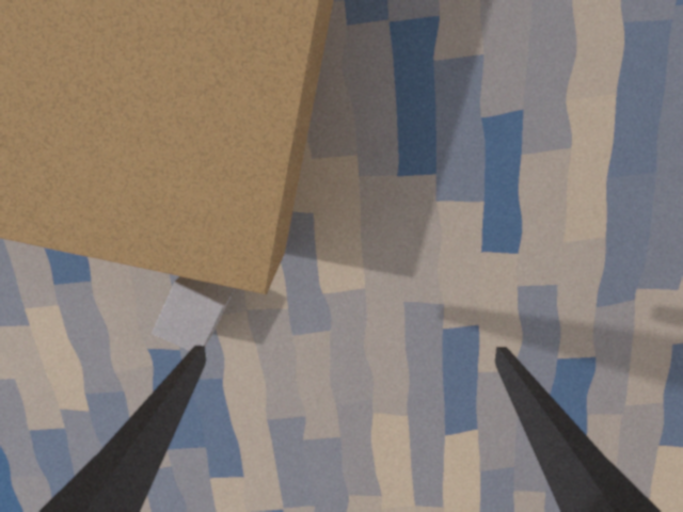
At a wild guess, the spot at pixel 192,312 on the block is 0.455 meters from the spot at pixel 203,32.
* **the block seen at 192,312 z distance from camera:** 0.213 meters
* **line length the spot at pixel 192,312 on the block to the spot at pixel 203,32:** 0.115 meters
